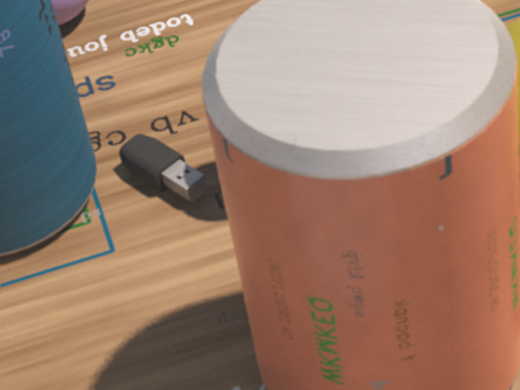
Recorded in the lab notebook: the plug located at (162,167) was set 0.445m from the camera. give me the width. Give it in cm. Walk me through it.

Depth = 44.5 cm (from the question)
Endpoints: (151, 186), (175, 150)
Apparent size = √((175 - 151)² + (186 - 150)²) = 43 px
Focal length ≈ 1510 px
Actual size = depth × apparent size / focal length = 44.5 × 43 / 1510 = 1.3 cm
